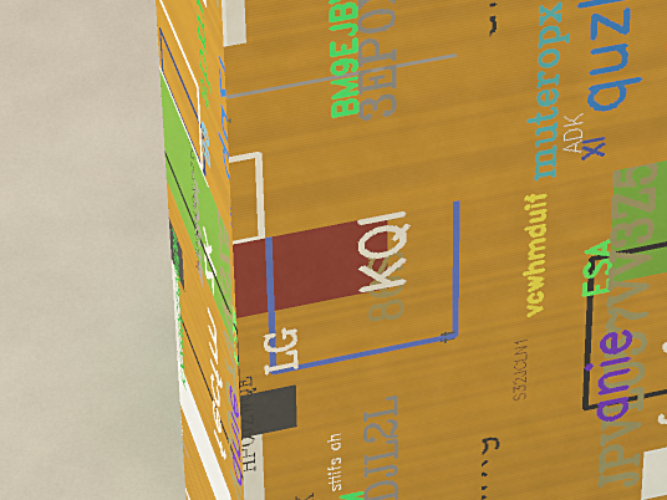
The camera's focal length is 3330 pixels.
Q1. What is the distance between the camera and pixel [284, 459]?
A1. 648 millimetres

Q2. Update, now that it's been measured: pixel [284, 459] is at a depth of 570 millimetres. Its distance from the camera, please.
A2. 570 millimetres

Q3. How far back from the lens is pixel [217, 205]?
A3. 544 millimetres

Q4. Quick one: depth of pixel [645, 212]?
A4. 558 millimetres

